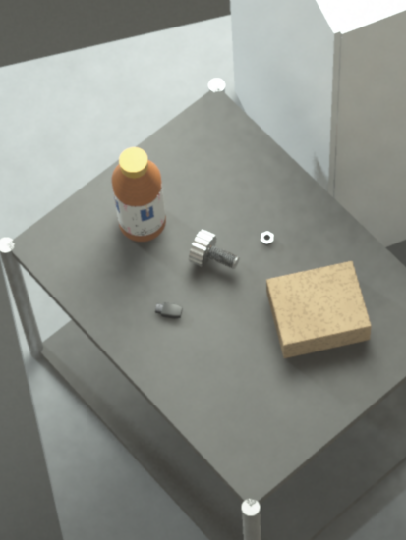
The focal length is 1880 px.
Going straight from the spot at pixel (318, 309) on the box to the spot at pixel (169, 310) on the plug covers 0.16 metres.
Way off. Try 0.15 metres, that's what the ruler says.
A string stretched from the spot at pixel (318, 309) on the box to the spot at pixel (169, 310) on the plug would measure 0.15 metres.
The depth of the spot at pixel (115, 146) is 2.28 metres.
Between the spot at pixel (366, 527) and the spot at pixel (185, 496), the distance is 0.2 metres.
